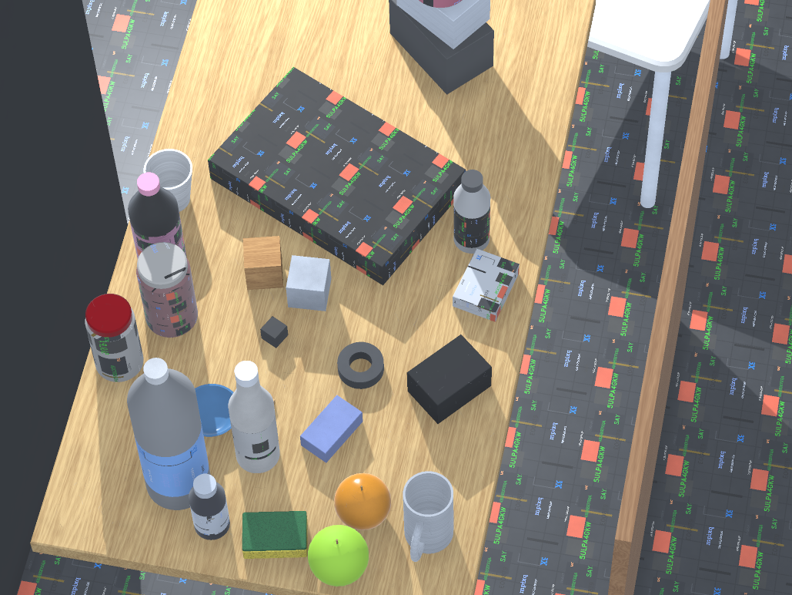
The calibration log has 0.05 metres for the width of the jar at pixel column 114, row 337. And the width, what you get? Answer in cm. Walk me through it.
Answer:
Actual size: about 5.0 cm (as stated)
No estimate is needed, so the answer is 5.0 cm.
